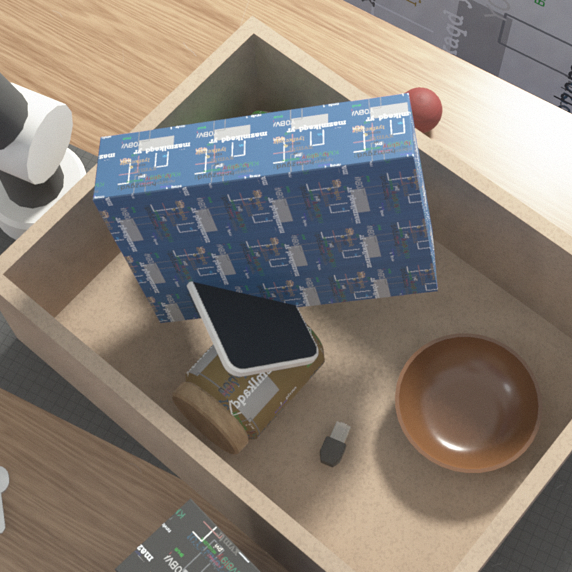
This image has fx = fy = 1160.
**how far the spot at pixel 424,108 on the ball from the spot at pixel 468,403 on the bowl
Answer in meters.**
~0.256 m

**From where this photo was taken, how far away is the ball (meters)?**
~0.985 m

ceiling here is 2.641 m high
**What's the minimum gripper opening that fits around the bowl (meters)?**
~0.112 m

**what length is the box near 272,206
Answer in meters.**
~0.214 m

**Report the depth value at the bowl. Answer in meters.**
~0.907 m

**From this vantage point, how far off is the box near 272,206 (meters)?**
~0.765 m

